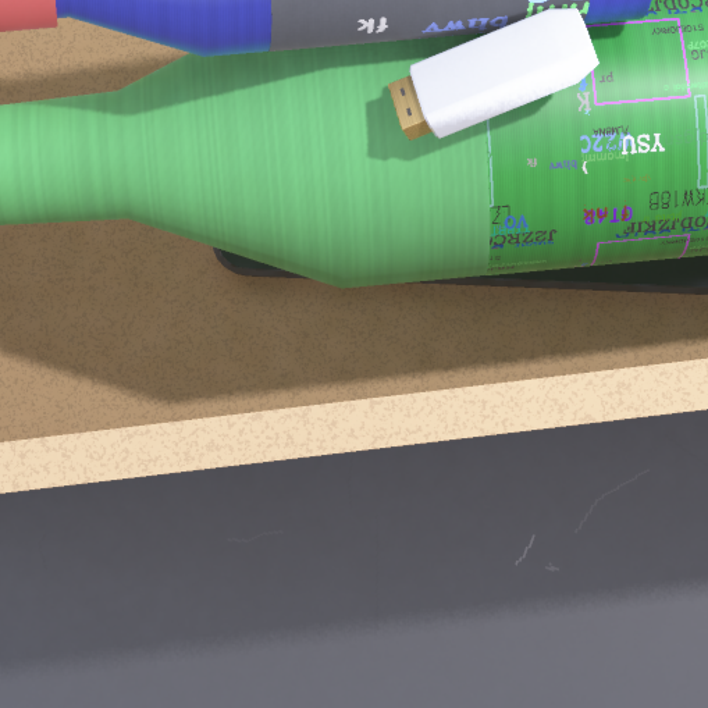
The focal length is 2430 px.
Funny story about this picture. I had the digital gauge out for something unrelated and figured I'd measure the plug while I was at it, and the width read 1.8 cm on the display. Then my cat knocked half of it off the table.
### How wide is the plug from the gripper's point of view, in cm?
The plug has a width of 1.8 cm.

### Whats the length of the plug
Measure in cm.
The span of the plug along its longest direction is 4.7 cm.

